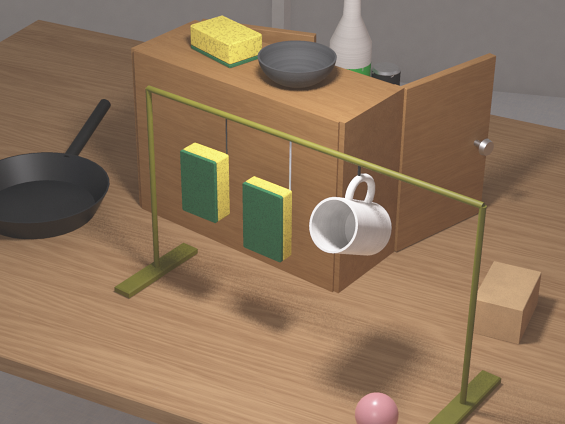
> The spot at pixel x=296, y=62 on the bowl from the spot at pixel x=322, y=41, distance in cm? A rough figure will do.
243 centimeters
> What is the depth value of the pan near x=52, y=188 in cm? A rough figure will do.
221 centimeters
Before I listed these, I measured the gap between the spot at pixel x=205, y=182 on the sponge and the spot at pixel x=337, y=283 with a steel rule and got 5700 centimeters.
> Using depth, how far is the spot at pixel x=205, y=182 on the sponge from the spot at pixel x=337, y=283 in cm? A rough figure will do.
5700 centimeters can't be right. It looks like about 28 centimeters.
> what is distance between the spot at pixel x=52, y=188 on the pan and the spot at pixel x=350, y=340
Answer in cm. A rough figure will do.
65 centimeters
